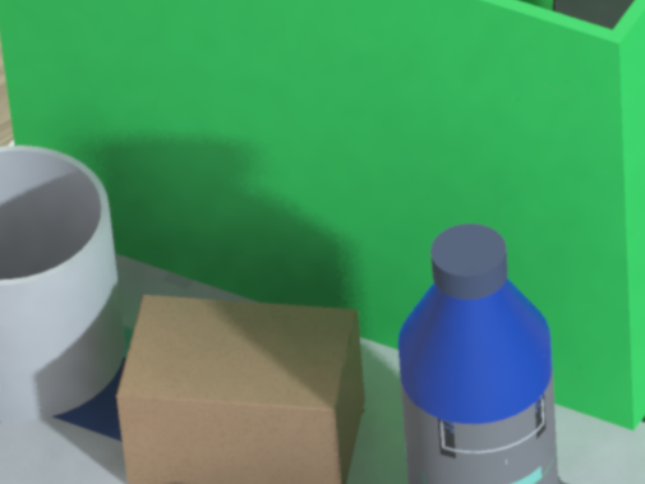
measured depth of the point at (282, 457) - 2.45 metres
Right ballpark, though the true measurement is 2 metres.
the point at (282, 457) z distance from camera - 2 metres
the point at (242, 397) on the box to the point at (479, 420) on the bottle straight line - 0.1 metres
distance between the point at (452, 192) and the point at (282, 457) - 0.11 metres
